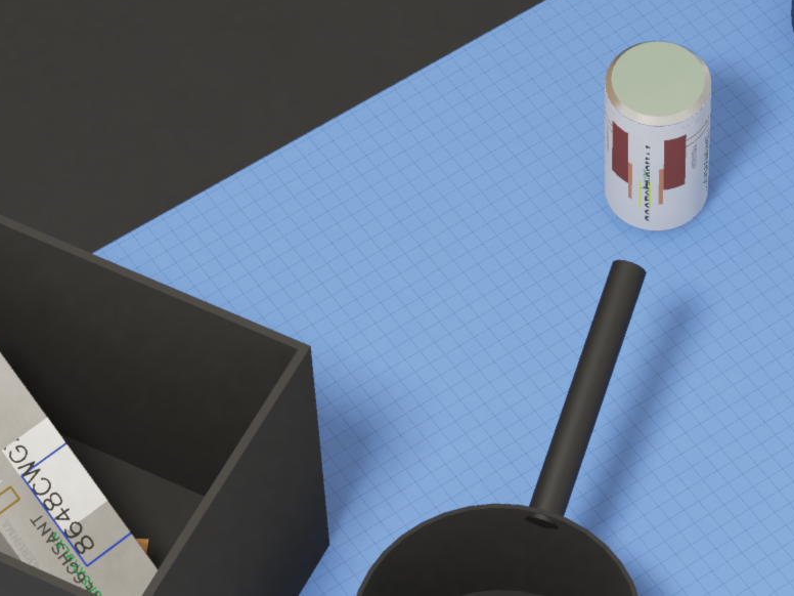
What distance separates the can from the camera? 2.79 m
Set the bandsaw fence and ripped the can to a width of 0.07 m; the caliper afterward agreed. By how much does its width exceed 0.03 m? 0.04 m
